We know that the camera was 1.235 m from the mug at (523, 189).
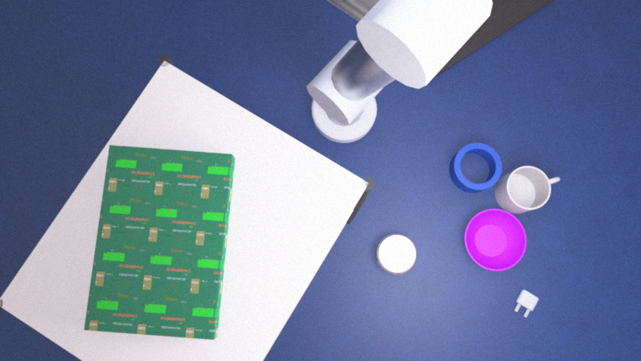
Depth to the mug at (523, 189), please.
1.235 m
